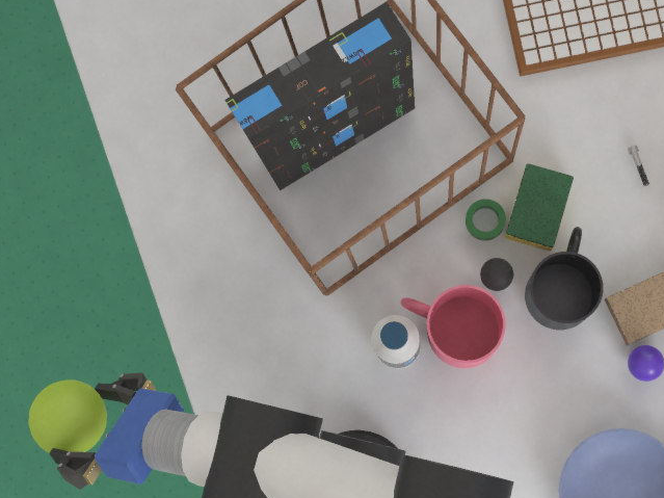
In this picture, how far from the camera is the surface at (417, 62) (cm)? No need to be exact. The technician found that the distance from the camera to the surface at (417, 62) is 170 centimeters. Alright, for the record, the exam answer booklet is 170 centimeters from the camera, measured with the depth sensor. The surface at (417, 62) sits 170 centimeters from the camera.
